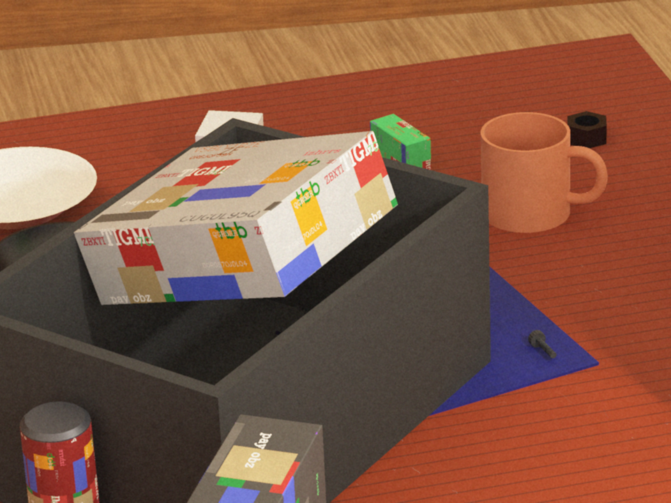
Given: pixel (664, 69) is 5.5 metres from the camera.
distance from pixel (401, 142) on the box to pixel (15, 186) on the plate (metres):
0.5
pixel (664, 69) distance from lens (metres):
5.5
